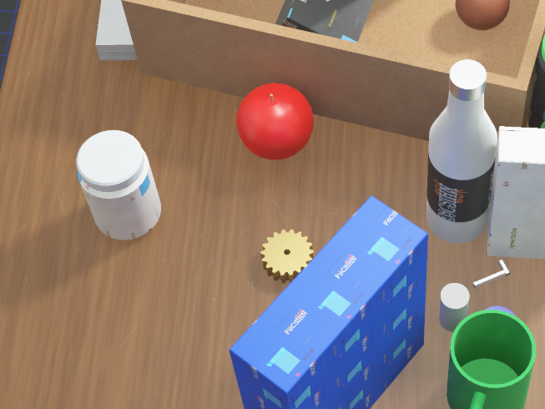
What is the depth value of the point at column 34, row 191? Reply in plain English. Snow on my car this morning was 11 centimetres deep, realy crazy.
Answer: Seen from the camera, the point at column 34, row 191 lies at a depth of 132.2 centimetres.
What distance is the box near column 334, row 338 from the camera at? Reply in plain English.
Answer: Relative to the camera, the box near column 334, row 338 sits at a depth of 98.6 centimetres.
